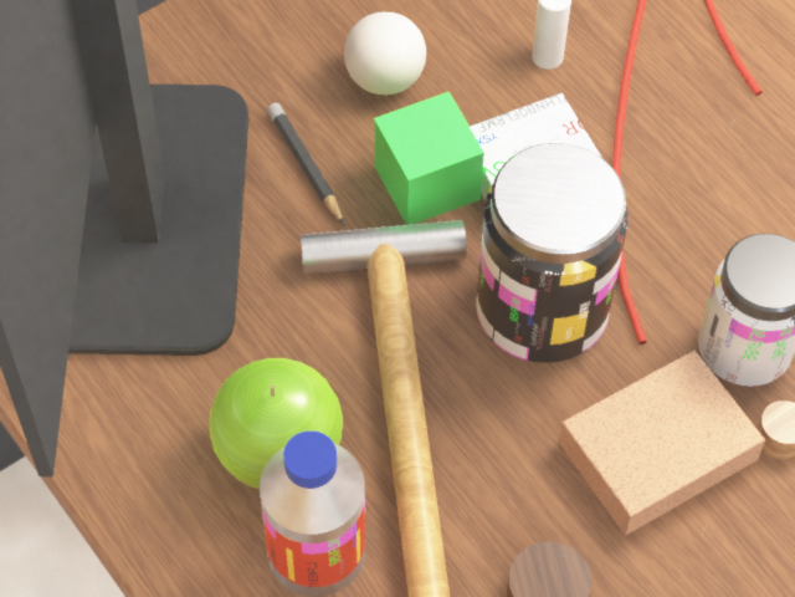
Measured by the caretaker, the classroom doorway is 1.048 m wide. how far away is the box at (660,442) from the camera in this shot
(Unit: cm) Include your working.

True size ≈ 10.7 cm
Edges: (588, 482), (732, 399)
Size in the image = sqrt((732 - 588)^2 + (482 - 399)^2) = 166 px
Focal length ≈ 1870 px
Depth = focal length * true size / size in the image = 1870 * 10.7 / 166 = 120.5 cm
